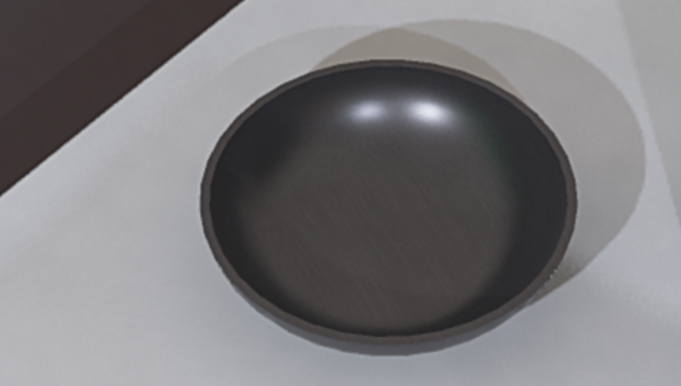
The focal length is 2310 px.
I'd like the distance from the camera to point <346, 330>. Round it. Close to 0.69 m.
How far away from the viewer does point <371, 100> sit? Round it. Somewhere near 0.74 m.
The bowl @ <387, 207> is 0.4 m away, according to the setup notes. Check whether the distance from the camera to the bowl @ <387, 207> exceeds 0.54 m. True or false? false
